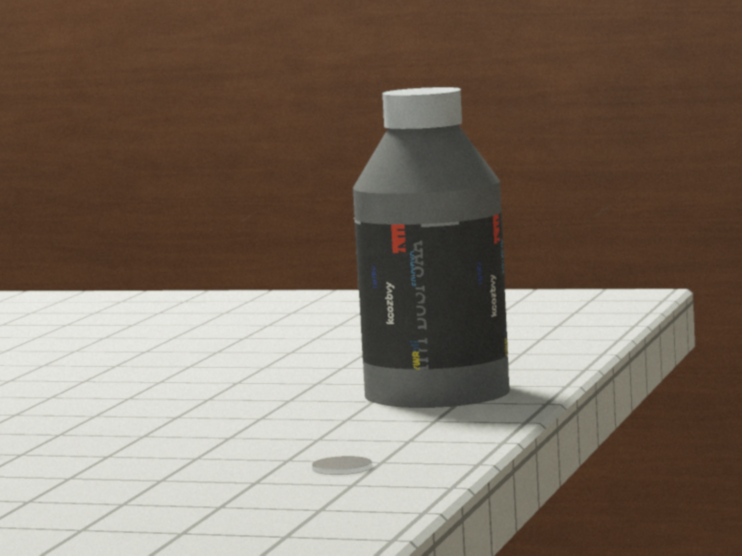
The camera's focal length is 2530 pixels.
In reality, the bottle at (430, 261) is 6 centimeters wide.
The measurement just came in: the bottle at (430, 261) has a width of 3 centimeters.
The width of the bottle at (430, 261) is 3 centimeters.
